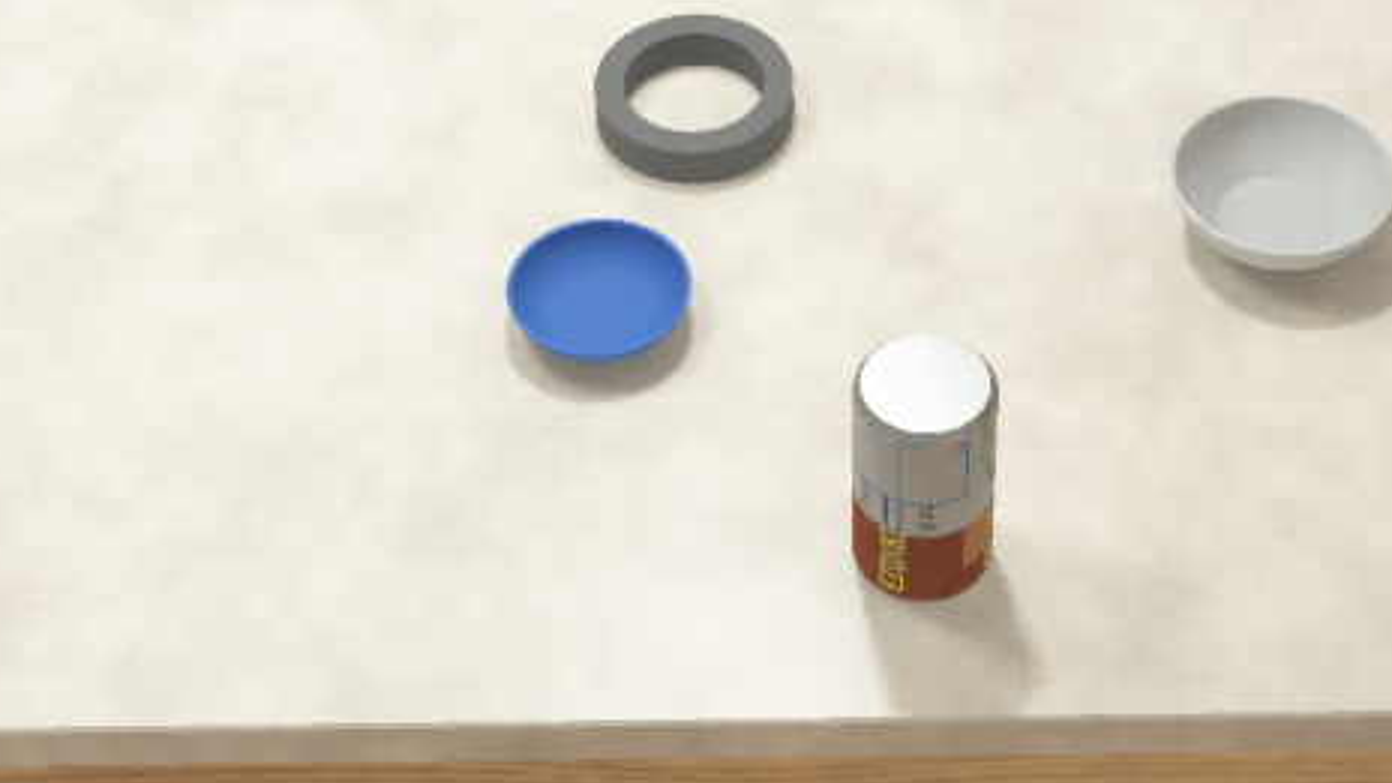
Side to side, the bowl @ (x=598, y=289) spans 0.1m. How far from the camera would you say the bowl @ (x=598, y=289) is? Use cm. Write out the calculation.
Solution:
Physical size ≈ 10.0 cm, as given
Edge pixels: (508, 291), (691, 291)
Size in the image = 691 - 508 = 183 px
Focal length ≈ 3300 px
Distance from the camera = focal length * physical size / size in the image = 3300 * 10.0 / 183 = 180.3 cm
